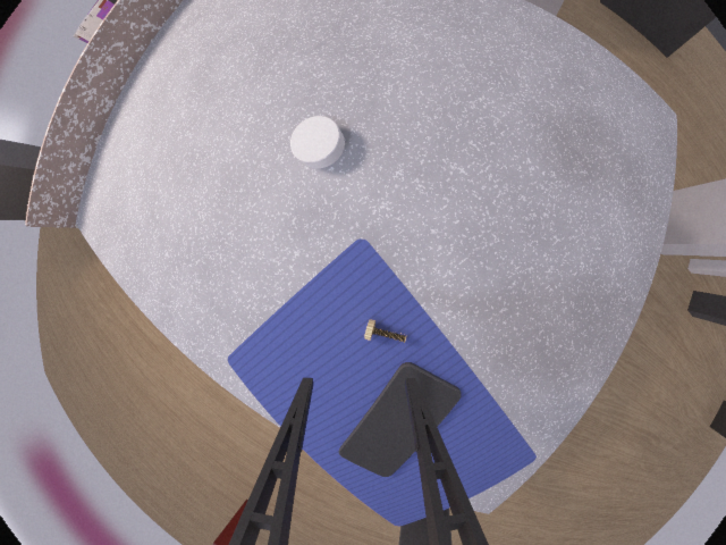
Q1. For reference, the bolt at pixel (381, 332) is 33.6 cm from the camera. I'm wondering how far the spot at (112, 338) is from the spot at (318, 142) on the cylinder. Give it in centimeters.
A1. Around 313.2 cm.

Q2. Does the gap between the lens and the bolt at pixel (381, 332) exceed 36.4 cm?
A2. No.

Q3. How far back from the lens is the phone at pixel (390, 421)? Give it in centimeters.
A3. Around 34.7 cm.

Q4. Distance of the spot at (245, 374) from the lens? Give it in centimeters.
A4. Around 39.7 cm.

